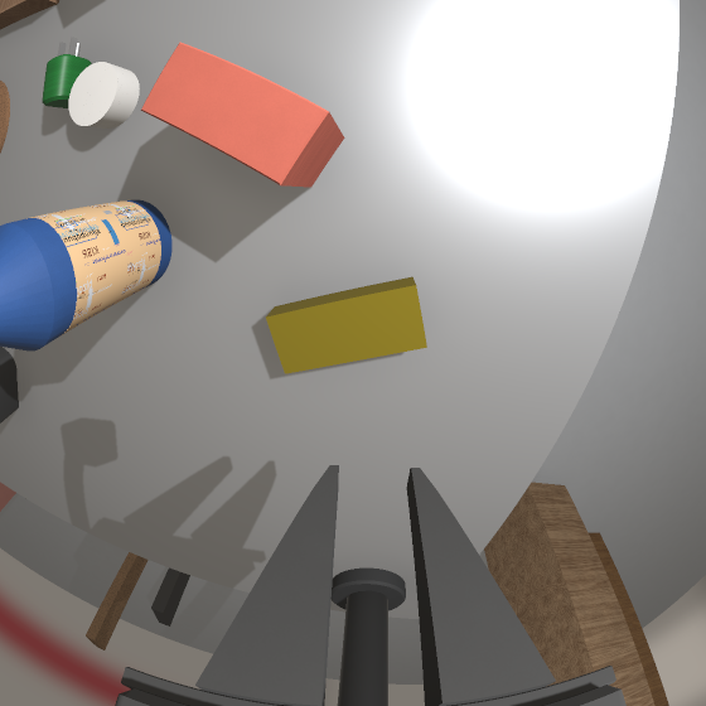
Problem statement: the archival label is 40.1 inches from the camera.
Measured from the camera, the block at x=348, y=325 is 8.7 inches away.
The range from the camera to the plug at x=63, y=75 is 5.5 inches.
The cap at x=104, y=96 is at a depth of 6.1 inches.
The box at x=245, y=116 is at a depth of 4.9 inches.
